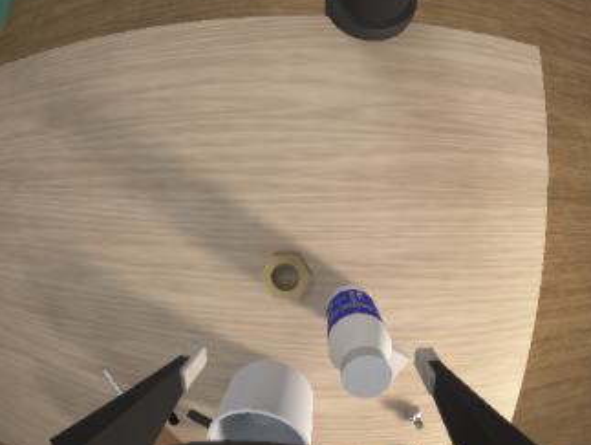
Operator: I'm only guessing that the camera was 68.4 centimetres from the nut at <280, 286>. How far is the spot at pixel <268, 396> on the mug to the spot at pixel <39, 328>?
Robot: 32.9 centimetres
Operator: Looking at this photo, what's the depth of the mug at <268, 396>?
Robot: 25.4 centimetres
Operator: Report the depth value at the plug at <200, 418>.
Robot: 32.4 centimetres
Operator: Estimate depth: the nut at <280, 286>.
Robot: 30 centimetres
